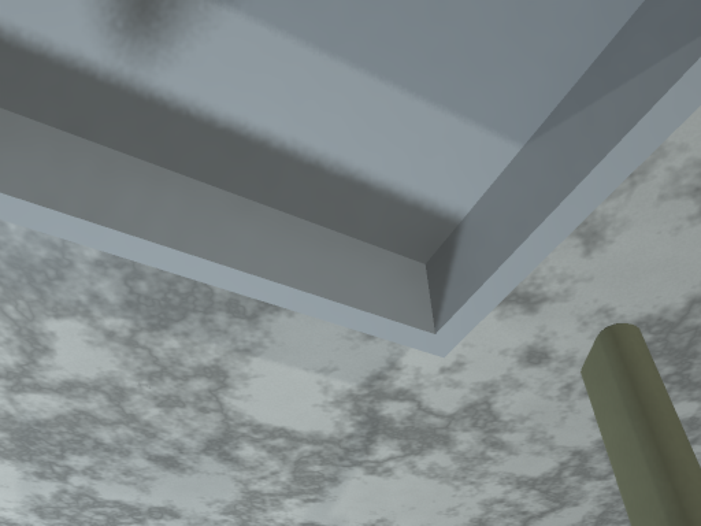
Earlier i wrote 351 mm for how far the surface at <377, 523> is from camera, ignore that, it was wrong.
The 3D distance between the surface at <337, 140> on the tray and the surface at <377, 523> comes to 221 mm.
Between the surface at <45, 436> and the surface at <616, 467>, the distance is 213 mm.
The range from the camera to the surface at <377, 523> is 290 mm.
